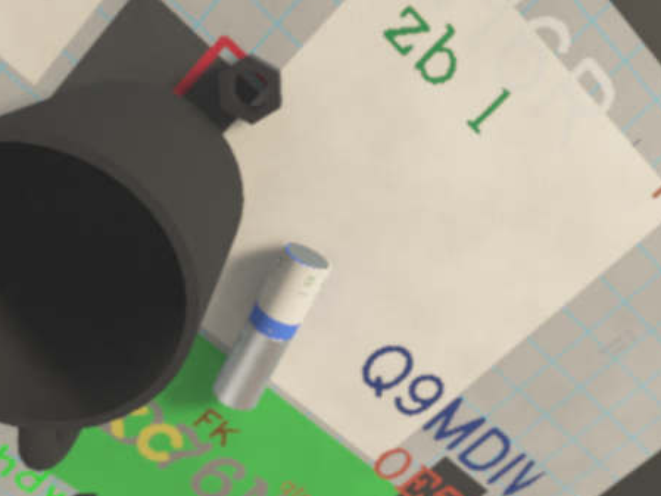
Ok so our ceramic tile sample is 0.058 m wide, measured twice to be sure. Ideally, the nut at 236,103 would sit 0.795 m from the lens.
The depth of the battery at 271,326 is 0.235 m.
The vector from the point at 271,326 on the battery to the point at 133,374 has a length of 0.062 m.
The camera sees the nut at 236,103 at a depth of 0.216 m.
